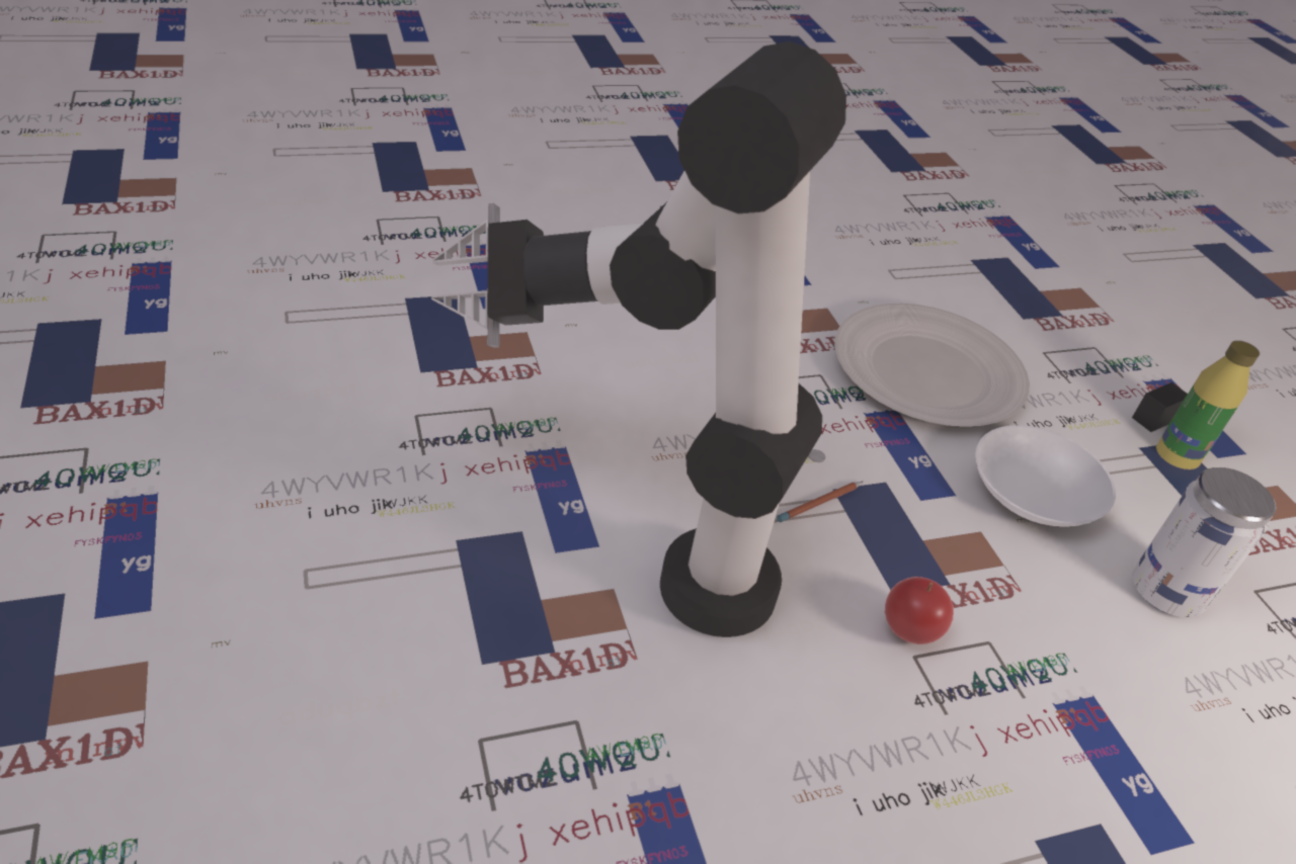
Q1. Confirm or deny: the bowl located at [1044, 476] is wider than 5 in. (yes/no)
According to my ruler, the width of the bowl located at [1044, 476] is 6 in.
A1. yes

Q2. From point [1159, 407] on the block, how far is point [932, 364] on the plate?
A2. around 11 in

